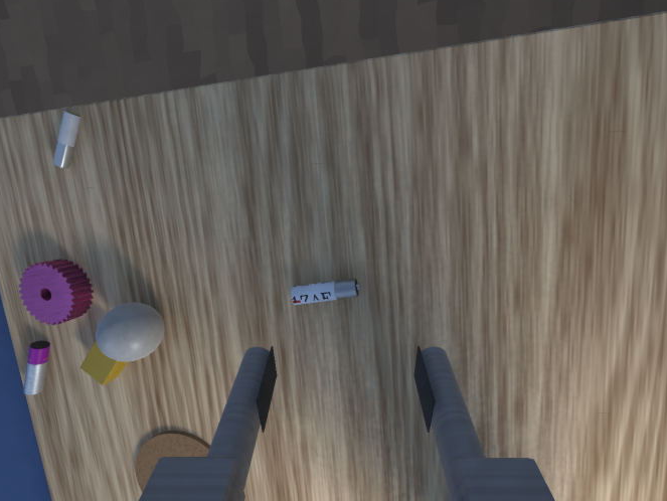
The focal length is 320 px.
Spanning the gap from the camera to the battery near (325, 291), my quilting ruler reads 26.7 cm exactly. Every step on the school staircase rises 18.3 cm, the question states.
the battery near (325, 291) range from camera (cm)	26.7
